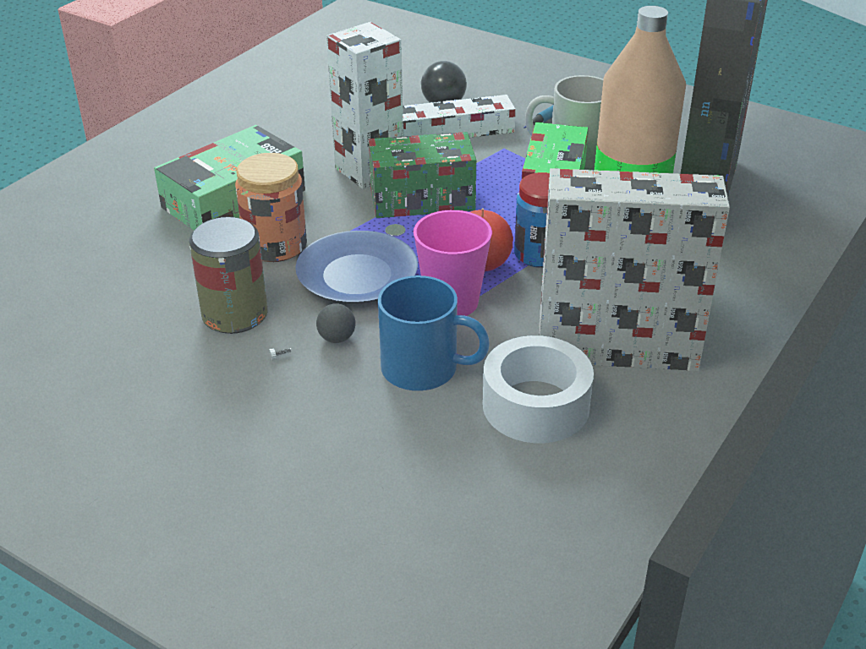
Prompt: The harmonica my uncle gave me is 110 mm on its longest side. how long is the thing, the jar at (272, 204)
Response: 128 mm

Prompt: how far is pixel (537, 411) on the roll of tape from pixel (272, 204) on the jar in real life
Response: 418 mm

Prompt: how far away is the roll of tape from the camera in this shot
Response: 1094 mm

